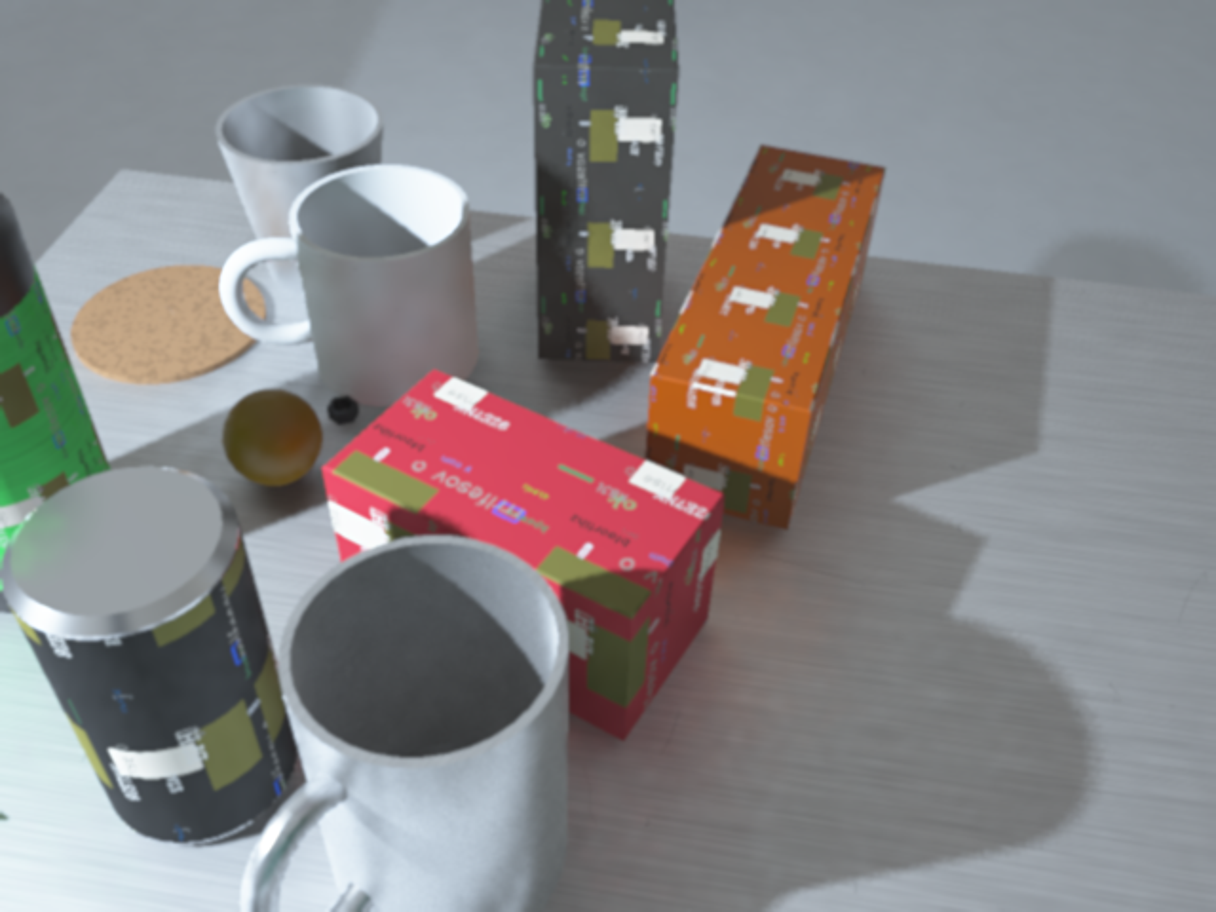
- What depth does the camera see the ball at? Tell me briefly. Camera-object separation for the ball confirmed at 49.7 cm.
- In camera coordinates, the ball has a depth of 49.7 cm.
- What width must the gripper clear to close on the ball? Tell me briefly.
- The physical width of the ball comes out to 4.1 cm.
